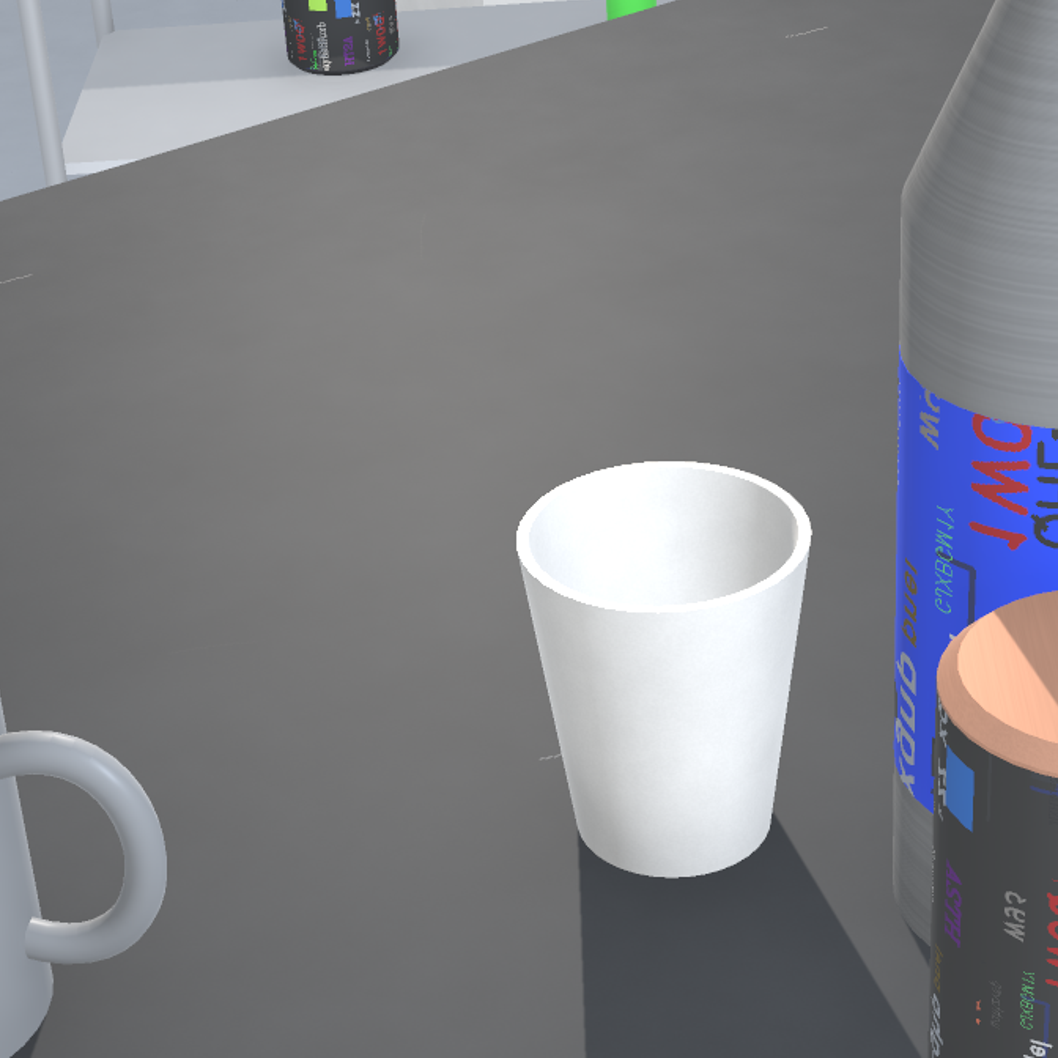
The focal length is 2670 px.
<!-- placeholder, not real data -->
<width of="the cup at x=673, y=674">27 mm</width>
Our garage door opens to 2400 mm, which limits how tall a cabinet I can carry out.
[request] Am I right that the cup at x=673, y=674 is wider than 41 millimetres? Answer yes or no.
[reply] yes
